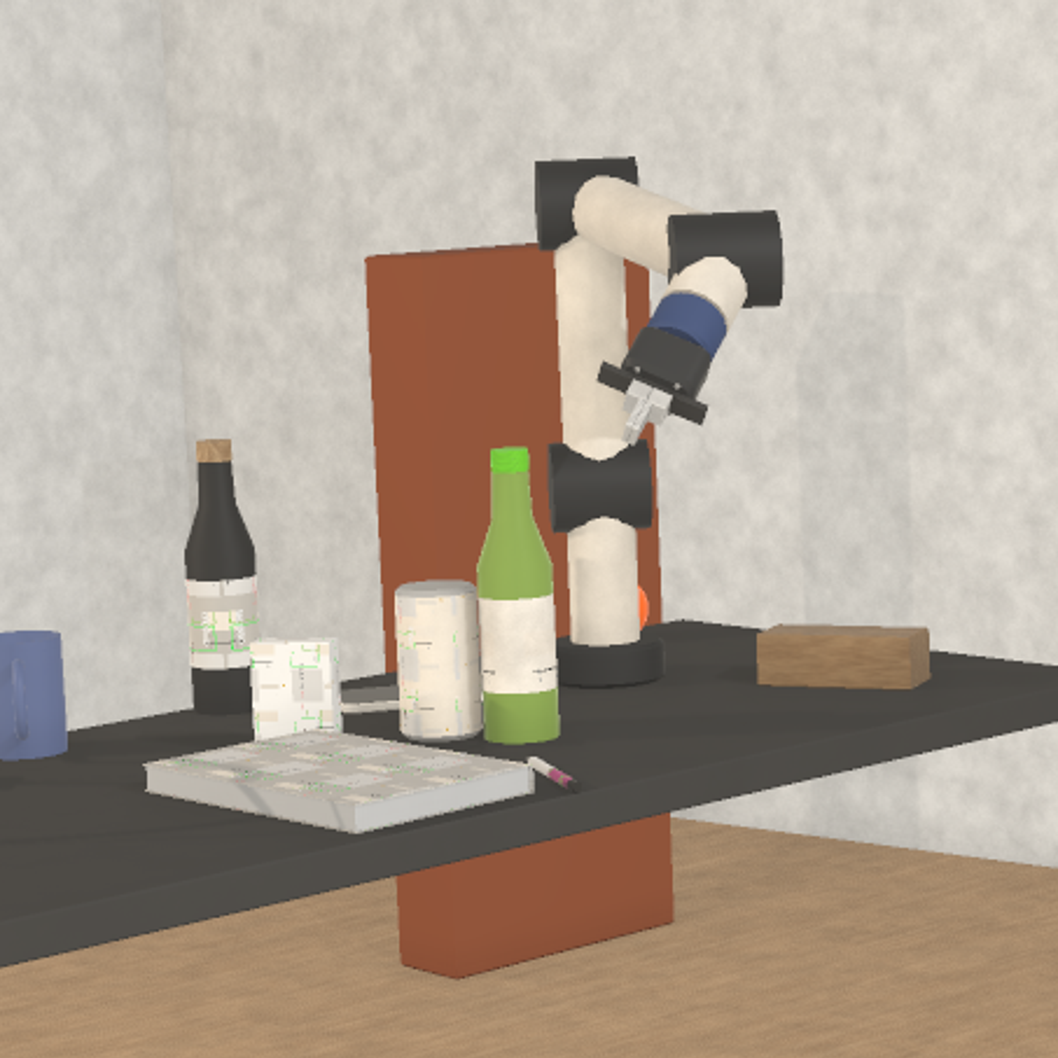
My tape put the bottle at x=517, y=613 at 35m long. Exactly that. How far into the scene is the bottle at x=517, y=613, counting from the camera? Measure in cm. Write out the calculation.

35m can't be right, so I'll go by the picture.
True span ≈ 23.1 cm
Edges: (509, 448), (522, 740)
Apparent span = √((522 - 509)² + (740 - 448)²) = 292 px
Focal length ≈ 3300 px
Distance = focal length × true span / apparent span = 3300 × 23.1 / 292 = 261.1 cm
